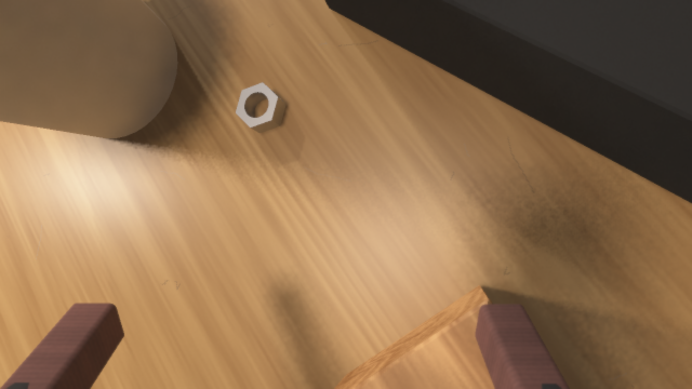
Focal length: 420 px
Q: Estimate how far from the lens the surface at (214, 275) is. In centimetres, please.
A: I'd say 16.8 centimeters.
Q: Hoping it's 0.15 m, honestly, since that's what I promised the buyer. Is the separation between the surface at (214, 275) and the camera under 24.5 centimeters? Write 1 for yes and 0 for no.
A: 1
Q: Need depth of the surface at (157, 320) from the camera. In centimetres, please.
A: Approximately 17.2 centimeters.
